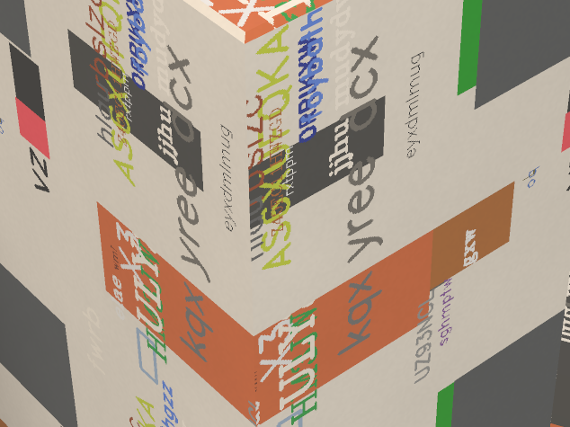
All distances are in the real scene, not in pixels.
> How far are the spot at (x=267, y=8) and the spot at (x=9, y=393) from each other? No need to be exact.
around 0.13 meters
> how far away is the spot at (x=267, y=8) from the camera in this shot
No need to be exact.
around 0.2 meters
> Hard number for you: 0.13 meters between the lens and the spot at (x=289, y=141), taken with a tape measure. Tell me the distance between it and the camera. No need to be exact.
0.13 meters
